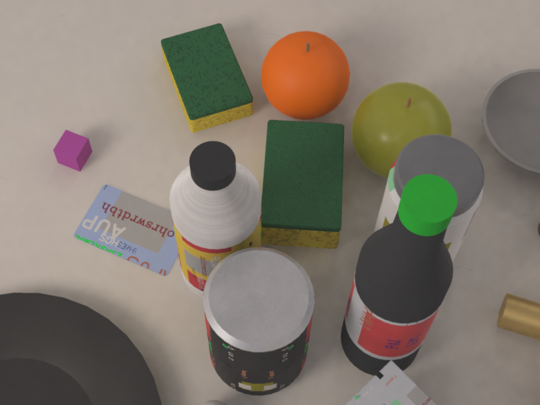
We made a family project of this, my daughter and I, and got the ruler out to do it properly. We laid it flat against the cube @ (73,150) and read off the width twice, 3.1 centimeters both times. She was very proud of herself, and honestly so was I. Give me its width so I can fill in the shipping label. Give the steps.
Actual size = 3.1 cm (from the question)
Answer: 3.1 cm
